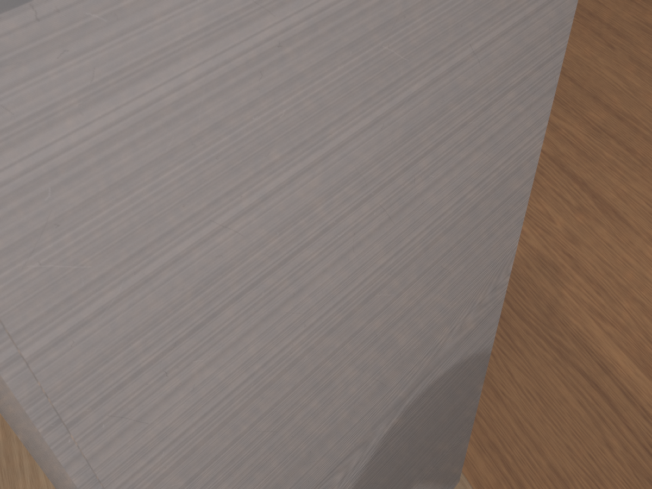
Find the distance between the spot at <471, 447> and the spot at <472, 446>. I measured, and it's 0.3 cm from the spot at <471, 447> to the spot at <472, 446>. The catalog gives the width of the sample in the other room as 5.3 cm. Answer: It's 0.3 cm.
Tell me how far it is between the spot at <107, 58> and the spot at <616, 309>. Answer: I get 145.9 cm.
